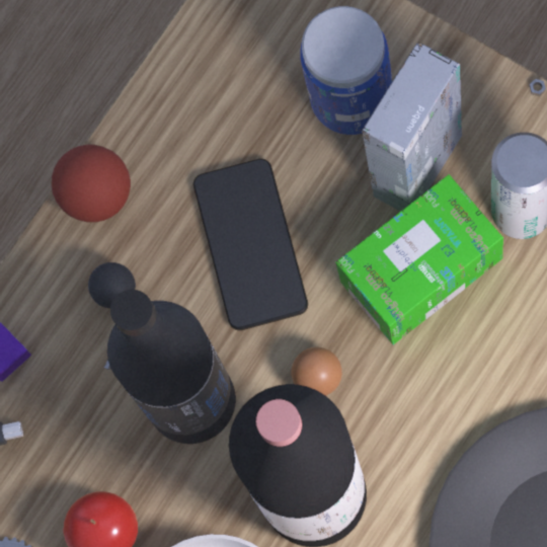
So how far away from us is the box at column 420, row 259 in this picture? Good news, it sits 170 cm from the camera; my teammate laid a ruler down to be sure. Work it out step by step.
Distance from the camera = 170.0 cm (given)
There's nothing to calculate: the depth is 170.0 cm.
